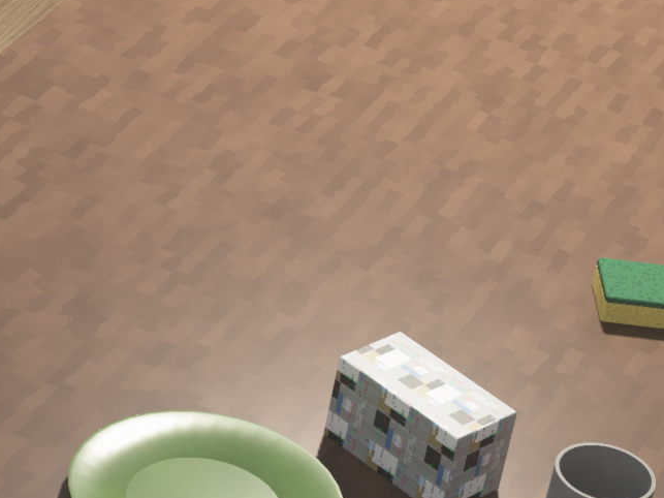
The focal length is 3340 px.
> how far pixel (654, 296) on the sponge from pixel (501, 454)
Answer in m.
0.31 metres
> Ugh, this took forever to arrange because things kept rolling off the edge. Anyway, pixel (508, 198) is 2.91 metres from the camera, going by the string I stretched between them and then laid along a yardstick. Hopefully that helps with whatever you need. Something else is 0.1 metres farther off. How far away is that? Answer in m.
3.01 metres
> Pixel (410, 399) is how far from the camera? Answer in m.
2.49 metres
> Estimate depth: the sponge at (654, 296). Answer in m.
2.76 metres
